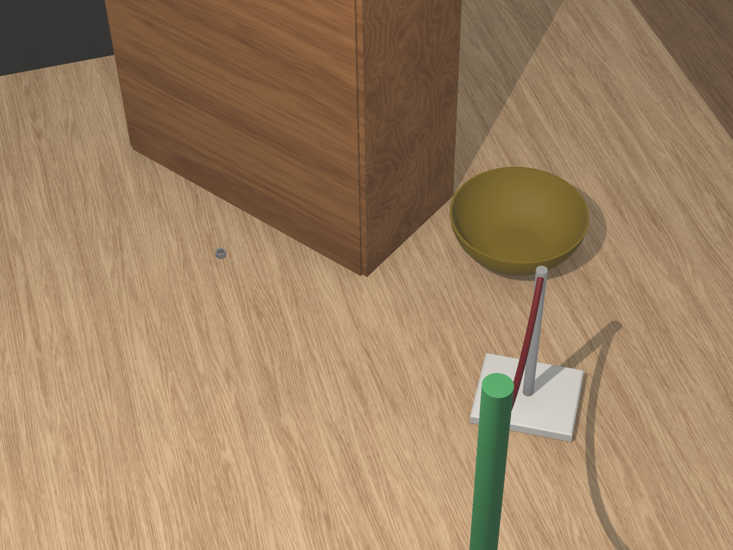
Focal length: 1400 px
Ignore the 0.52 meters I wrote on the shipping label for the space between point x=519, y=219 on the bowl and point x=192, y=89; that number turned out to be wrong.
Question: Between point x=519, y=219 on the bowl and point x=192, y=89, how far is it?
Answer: Approximately 0.46 meters

